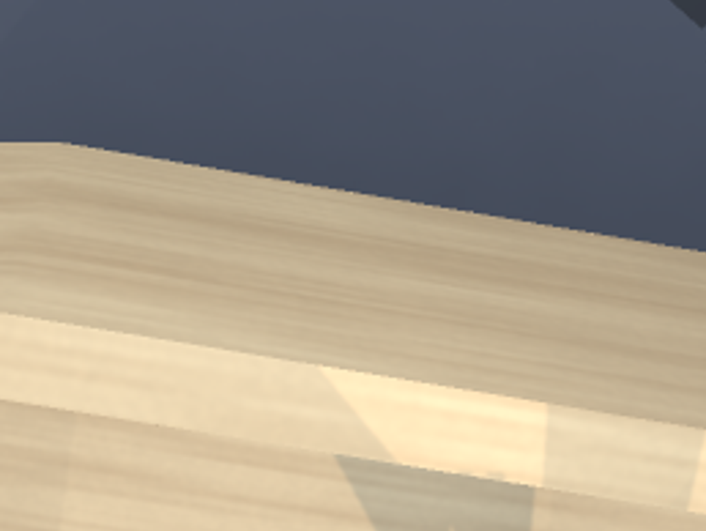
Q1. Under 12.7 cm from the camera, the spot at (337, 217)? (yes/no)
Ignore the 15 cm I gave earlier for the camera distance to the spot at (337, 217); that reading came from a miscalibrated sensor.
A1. Yes.

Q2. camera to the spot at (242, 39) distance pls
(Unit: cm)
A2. 10.6 cm.

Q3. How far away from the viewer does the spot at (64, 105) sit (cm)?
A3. 10.7 cm.

